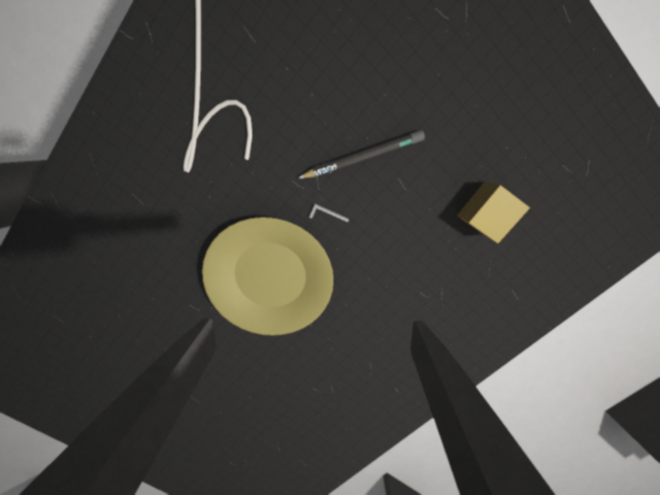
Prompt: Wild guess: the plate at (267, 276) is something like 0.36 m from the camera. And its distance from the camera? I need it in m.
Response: 0.389 m

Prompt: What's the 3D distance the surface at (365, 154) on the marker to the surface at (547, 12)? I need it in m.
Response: 0.225 m

